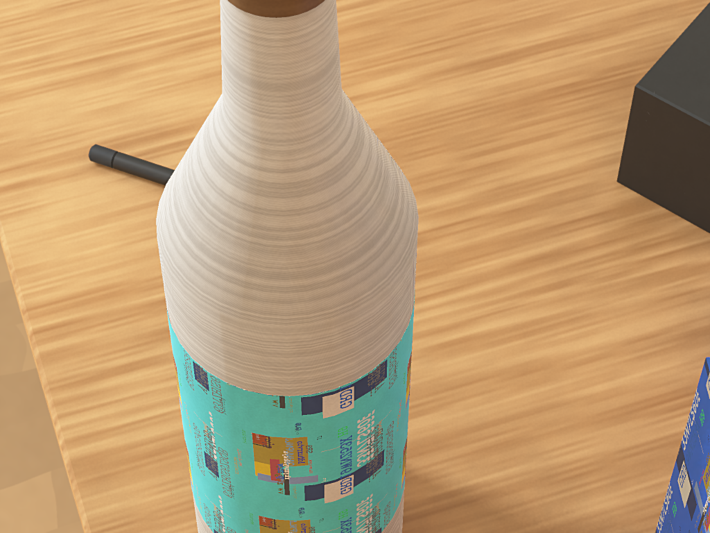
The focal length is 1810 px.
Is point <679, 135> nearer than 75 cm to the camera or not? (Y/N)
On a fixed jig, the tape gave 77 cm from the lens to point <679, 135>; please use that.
N.
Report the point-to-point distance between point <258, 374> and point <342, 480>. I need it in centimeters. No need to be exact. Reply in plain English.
I get 7 cm.
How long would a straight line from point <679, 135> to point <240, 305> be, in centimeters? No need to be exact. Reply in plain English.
I get 30 cm.
